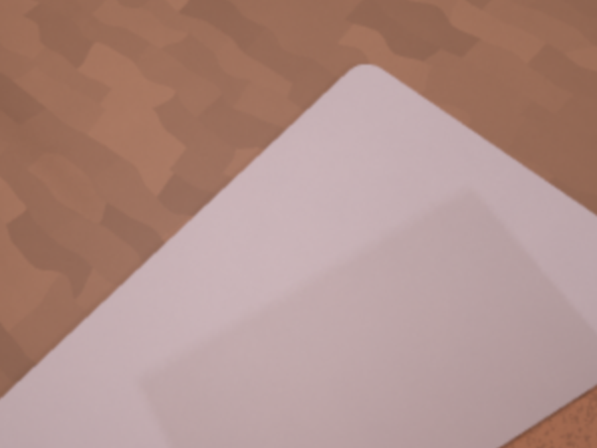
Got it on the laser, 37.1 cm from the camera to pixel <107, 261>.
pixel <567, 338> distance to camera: 34.8 cm
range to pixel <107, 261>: 37.1 cm
